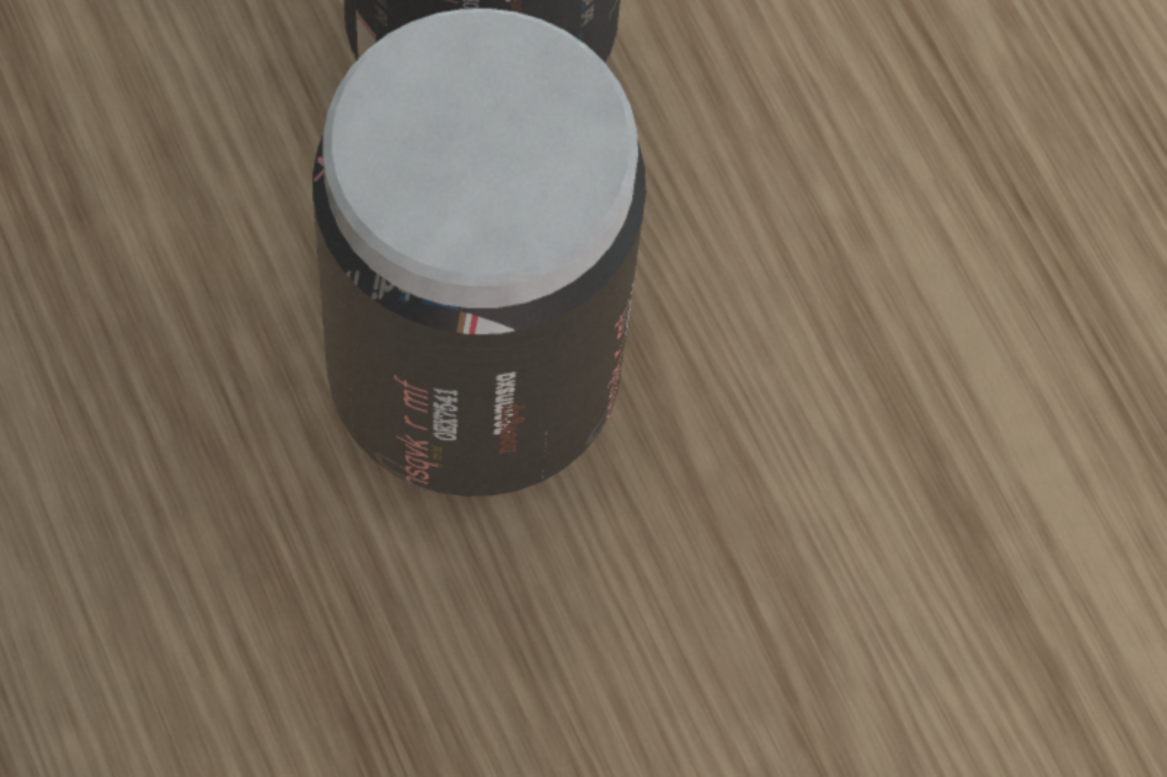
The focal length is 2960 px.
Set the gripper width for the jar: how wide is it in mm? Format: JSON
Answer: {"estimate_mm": 72}
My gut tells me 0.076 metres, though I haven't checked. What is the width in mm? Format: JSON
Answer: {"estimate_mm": 72}
